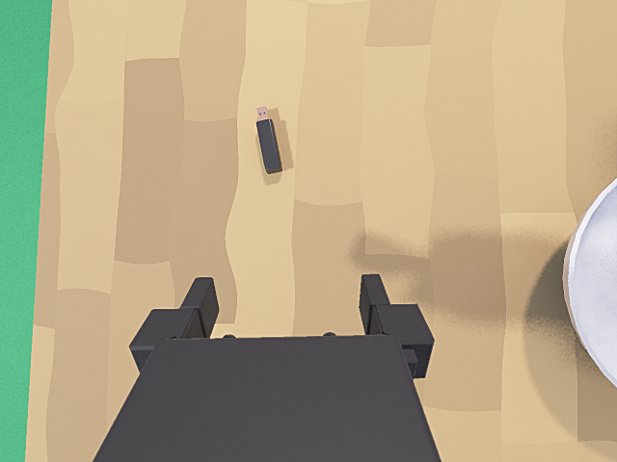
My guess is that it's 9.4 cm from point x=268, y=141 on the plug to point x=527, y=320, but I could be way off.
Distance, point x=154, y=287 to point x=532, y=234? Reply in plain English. Estimated: 30.9 cm.
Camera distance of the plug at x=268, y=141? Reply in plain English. 24.5 cm, roughly.
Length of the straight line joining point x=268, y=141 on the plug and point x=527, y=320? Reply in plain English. approx 24.6 cm
